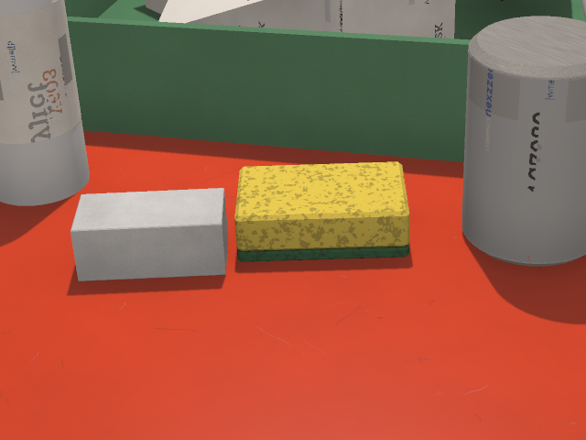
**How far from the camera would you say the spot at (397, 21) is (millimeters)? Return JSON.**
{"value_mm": 773}

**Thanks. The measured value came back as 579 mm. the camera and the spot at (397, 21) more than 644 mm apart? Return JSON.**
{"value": false}

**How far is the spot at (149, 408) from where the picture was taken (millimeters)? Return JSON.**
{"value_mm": 379}

